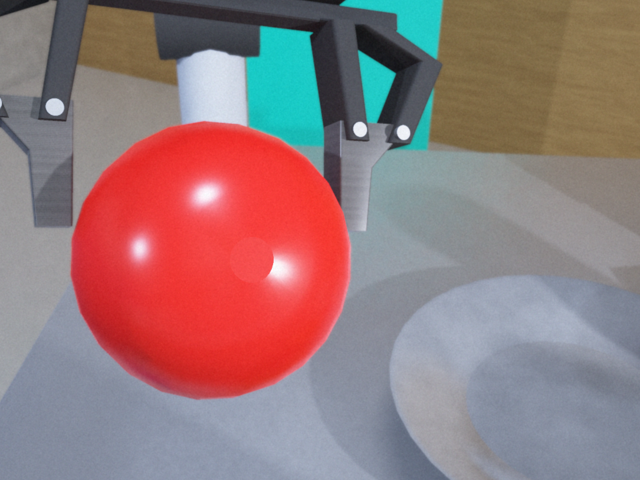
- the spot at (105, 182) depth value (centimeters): 19.2
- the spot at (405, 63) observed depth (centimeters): 24.3
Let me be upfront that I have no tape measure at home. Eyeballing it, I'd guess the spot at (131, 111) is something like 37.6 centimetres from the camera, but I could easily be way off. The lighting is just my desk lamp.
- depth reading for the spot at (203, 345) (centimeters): 18.1
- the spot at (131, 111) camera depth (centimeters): 316.1
